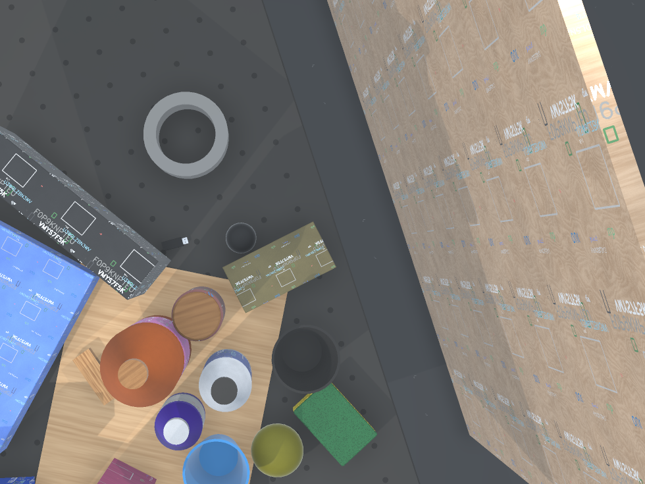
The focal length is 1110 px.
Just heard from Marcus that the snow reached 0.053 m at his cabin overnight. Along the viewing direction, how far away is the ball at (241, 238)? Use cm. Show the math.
True size ≈ 3.9 cm
Opposite edges: (230, 248), (251, 227)
Apparent size = √((251 − 230)² + (248 − 227)²) = 30 px
Depth = focal length × true size ÷ apparent size = 1110 × 3.9 ÷ 30 = 144.3 cm
